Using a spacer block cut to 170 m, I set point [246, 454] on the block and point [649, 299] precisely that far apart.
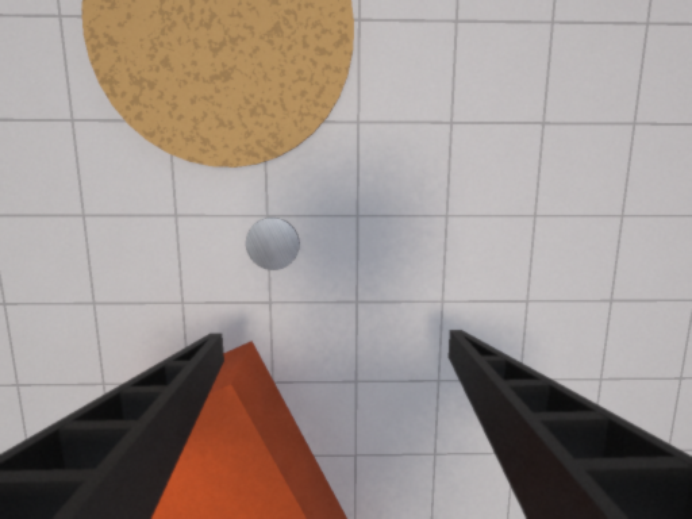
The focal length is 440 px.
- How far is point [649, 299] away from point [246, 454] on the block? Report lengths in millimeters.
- That 170 m doesn't fit this picture. I'd estimate 166 millimetres.
